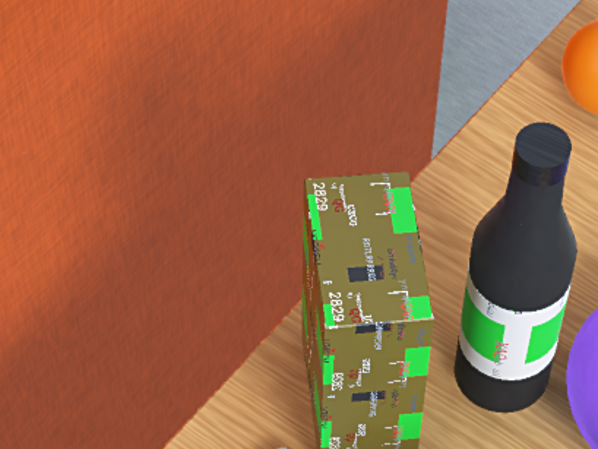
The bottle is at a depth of 108.8 centimeters.
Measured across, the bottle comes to 5.8 centimeters.
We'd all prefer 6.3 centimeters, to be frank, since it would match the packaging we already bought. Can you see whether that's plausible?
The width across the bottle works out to 5.8 centimeters.
